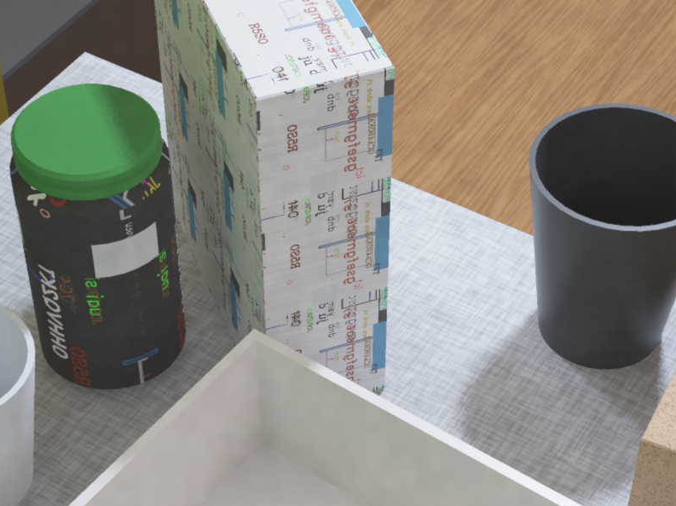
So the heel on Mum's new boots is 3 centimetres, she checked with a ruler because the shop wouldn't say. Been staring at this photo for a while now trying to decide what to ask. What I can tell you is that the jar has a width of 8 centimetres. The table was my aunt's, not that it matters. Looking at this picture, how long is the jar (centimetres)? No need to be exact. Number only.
17
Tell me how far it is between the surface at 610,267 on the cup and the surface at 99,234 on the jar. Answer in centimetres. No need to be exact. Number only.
27
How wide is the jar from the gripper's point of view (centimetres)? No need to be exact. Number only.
8
